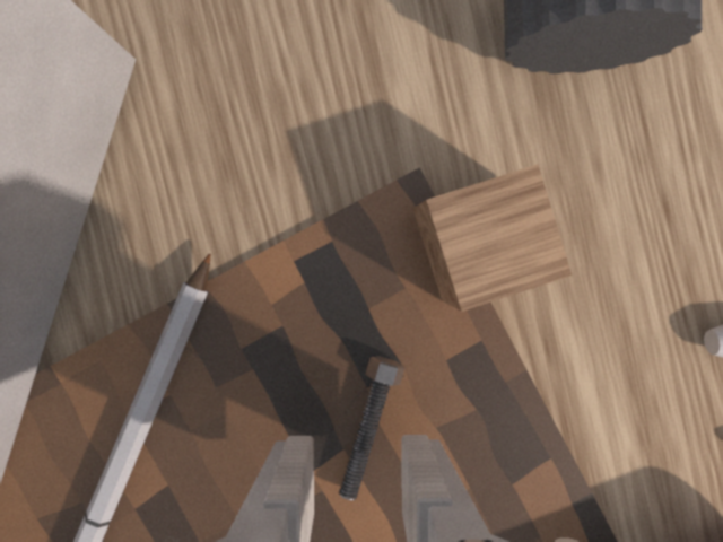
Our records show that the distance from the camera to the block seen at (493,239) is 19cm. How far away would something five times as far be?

95cm

